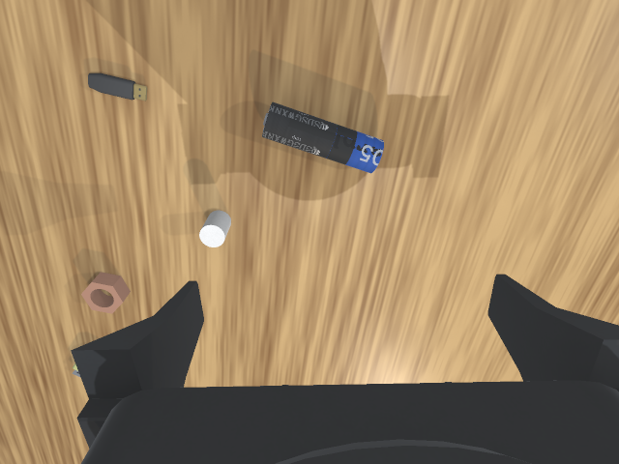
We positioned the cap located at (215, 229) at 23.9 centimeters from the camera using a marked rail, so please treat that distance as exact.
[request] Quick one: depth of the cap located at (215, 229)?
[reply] The depth is 23.9 centimeters.
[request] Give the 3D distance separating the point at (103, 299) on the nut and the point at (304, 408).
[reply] I get 26.4 centimeters.
